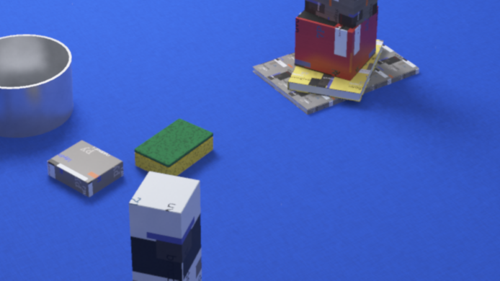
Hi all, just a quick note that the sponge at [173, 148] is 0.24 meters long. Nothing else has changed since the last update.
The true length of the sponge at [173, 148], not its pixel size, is 0.24 meters.
